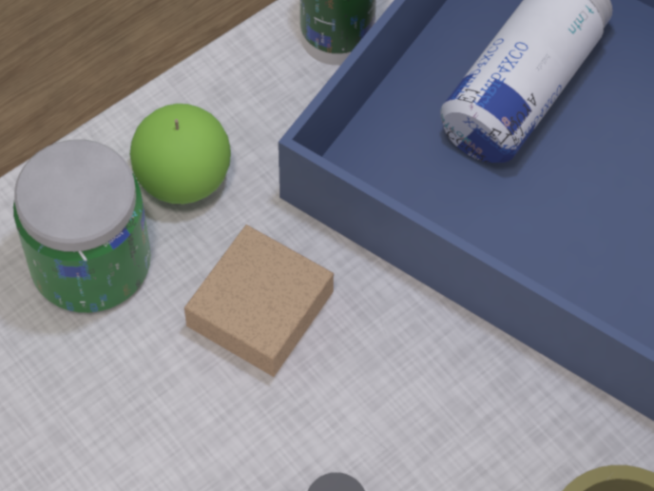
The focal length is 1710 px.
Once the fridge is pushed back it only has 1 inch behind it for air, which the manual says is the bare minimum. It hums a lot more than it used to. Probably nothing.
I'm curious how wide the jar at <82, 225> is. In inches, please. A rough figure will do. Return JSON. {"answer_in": 3}
